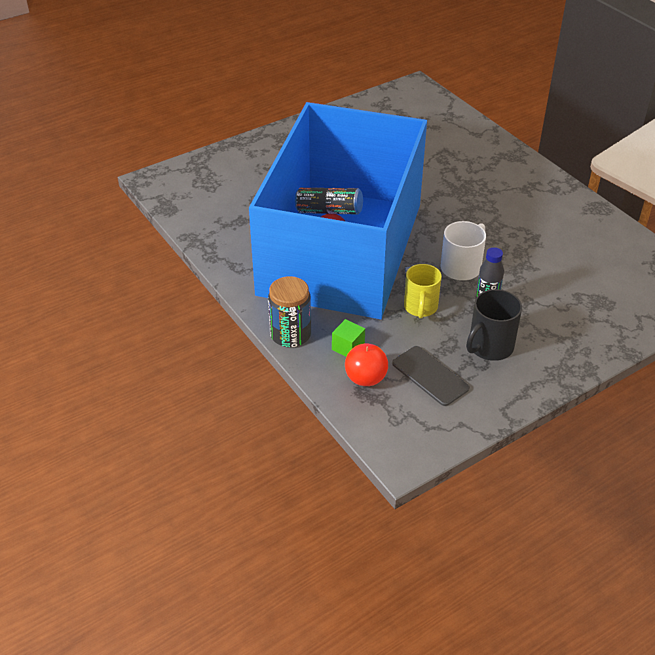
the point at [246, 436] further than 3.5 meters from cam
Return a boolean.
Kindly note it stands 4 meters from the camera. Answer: true
